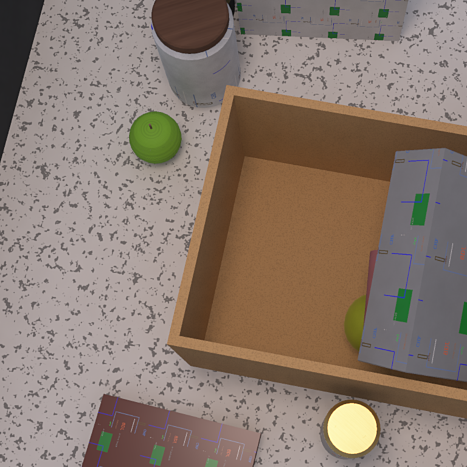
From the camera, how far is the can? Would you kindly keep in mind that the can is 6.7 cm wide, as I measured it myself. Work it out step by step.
Real size = 6.7 cm, as given
Edge pixels: (325, 417), (376, 443)
Size in the image = sqrt((376 - 325)**2 + (443 - 417)**2) = 57 px
Focal length ~ 840 px
Depth = focal length * real size / size in the image = 840 * 6.7 / 57 = 98.7 cm
